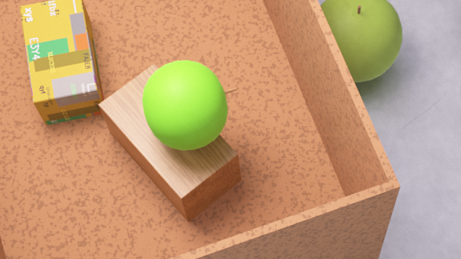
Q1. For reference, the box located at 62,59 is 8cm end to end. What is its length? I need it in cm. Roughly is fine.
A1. 8cm.

